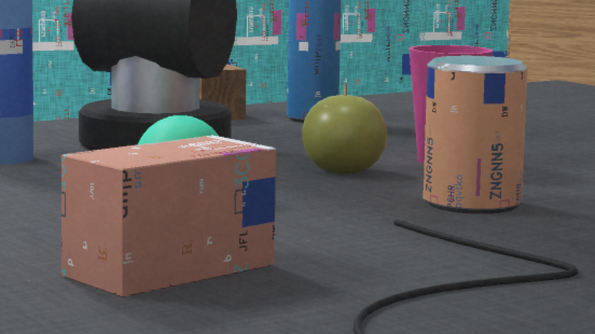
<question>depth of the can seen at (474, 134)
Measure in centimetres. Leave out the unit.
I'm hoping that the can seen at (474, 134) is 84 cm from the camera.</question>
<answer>109.3</answer>
